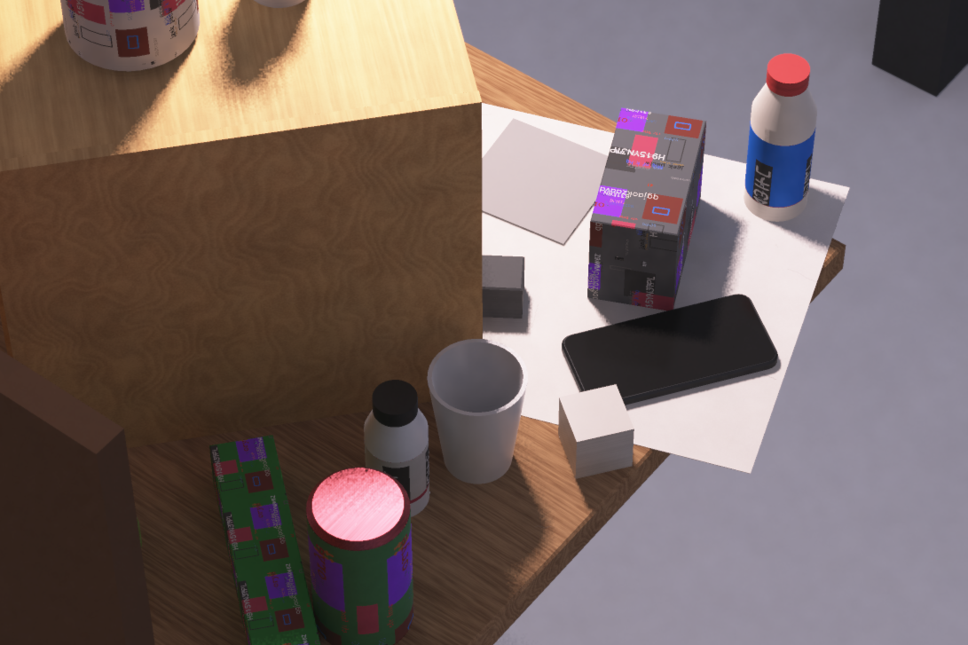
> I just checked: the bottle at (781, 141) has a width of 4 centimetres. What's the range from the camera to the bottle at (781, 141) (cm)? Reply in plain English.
The scene depth at the bottle at (781, 141) is 189cm.
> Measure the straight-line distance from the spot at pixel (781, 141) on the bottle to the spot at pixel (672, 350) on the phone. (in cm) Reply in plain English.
In the real scene, the spot at pixel (781, 141) on the bottle and the spot at pixel (672, 350) on the phone are separated by 15cm, point to point.
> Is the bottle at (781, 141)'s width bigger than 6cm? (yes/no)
no
